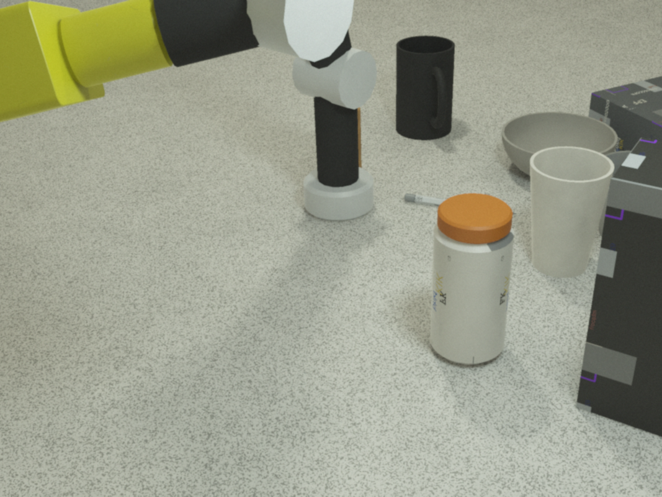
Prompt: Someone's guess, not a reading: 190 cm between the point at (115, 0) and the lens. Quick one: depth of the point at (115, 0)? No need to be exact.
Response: 171 cm

